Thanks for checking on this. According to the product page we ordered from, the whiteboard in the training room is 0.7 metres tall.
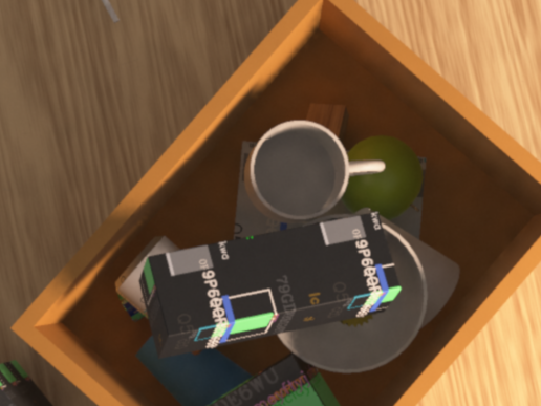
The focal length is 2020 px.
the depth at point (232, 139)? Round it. roughly 1.9 metres
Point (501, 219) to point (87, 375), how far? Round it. roughly 0.5 metres
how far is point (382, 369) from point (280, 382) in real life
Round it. roughly 0.2 metres
